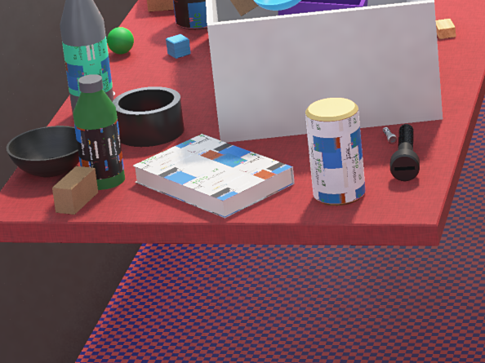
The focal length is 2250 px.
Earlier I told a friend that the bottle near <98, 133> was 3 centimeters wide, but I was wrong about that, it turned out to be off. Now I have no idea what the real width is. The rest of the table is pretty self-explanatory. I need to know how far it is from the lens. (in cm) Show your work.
Real size ≈ 5.5 cm
Edges: (75, 135), (118, 129)
Size in the image = √((118 - 75)² + (135 - 129)²) = 43 px
Depth = focal length · real size / size in the image = 2250 · 5.5 / 43 = 287.8 cm
